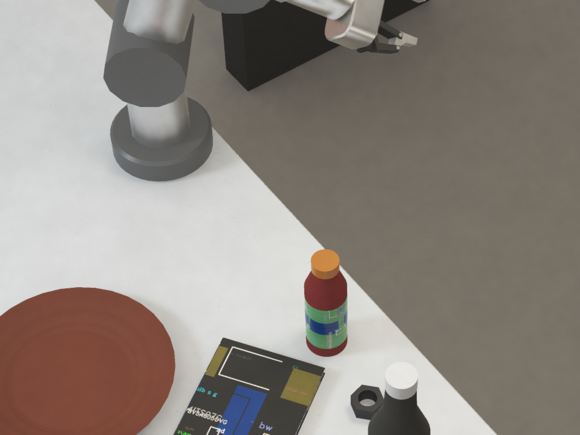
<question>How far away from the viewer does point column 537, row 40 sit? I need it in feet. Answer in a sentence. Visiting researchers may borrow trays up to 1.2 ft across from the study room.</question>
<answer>Point column 537, row 40 sits 10 ft from the camera.</answer>
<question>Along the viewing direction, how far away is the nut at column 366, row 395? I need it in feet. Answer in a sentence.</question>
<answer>Relative to the camera, the nut at column 366, row 395 sits at a depth of 5.4 ft.</answer>
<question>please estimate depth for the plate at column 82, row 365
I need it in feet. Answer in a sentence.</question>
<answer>Relative to the camera, the plate at column 82, row 365 sits at a depth of 5.6 ft.</answer>
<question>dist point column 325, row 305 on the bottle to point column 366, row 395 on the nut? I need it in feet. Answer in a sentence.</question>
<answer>A straight line from point column 325, row 305 on the bottle to point column 366, row 395 on the nut would be 0.4 ft long.</answer>
